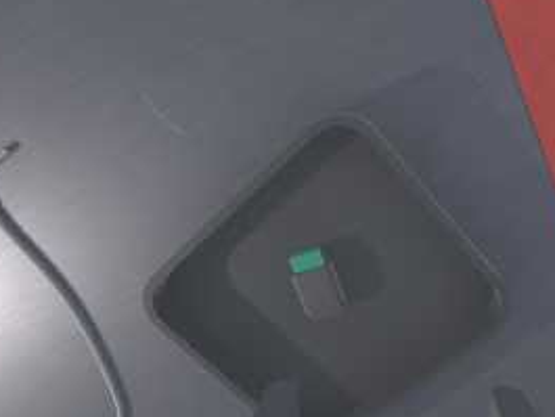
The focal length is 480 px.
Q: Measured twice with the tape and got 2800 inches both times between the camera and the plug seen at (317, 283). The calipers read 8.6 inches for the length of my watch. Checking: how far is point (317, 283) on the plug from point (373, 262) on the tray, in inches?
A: 1.6 inches
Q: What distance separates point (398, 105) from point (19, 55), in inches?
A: 8.9 inches
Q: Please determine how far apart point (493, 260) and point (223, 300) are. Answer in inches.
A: 7.5 inches
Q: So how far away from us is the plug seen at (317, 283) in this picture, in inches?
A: About 12.4 inches, going by the photo. Is 2800 inches a typo?
